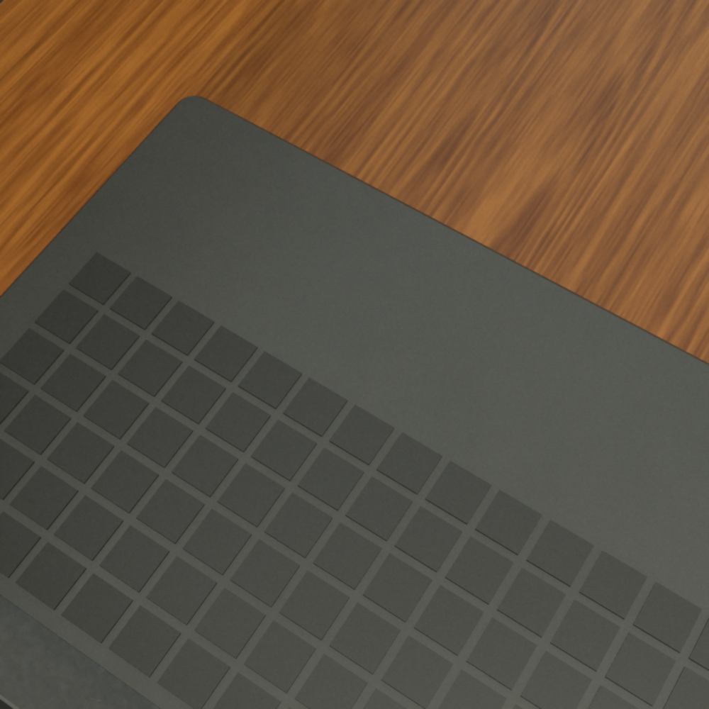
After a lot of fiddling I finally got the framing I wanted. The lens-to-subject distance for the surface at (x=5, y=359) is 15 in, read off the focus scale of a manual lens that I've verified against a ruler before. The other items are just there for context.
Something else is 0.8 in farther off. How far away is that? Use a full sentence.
It works out to 15.8 in.
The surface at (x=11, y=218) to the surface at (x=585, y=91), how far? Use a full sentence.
Taking depth into account, the surface at (x=11, y=218) and the surface at (x=585, y=91) are 9.2 in apart.
